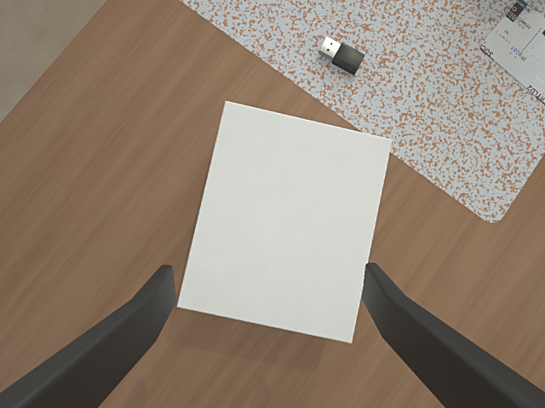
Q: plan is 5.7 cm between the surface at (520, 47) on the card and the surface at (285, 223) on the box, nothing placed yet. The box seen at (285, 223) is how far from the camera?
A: 16.3 cm or so.
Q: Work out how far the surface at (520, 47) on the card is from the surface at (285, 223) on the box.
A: Estimated: 23.5 cm.
